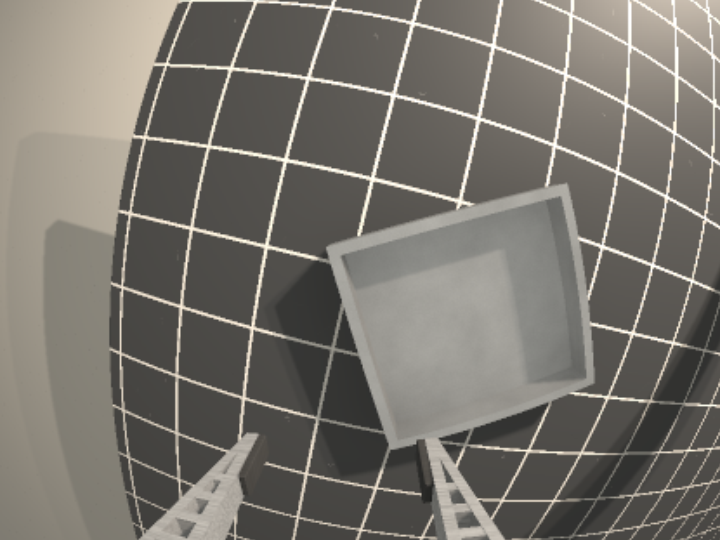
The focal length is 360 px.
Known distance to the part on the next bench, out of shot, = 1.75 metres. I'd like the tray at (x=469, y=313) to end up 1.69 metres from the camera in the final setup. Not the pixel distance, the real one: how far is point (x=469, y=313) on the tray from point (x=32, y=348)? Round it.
1.87 metres

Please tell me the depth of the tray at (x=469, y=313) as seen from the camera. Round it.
0.23 metres

